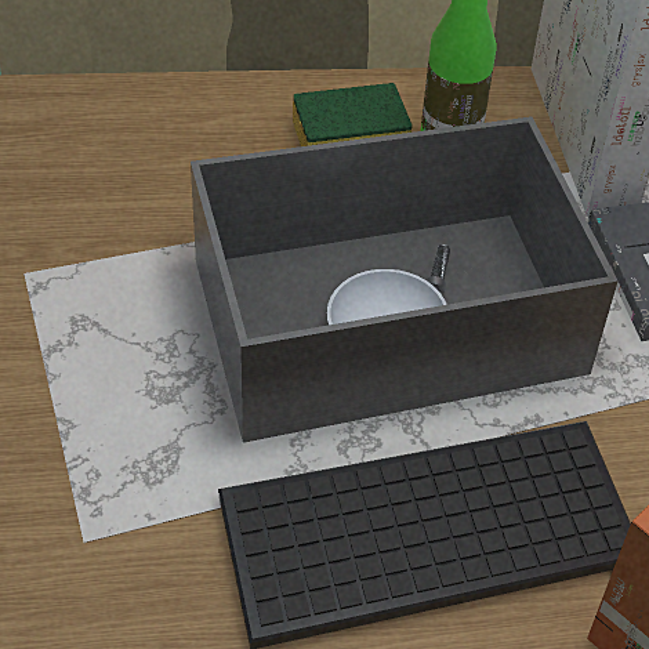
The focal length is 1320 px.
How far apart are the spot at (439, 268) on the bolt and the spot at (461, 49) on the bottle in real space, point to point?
around 196 mm
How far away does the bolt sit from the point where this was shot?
around 1174 mm
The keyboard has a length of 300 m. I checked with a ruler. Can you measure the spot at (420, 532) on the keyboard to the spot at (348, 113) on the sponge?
around 455 mm
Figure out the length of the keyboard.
It looks closer to 300 mm, so I'd double-check that 300 m.
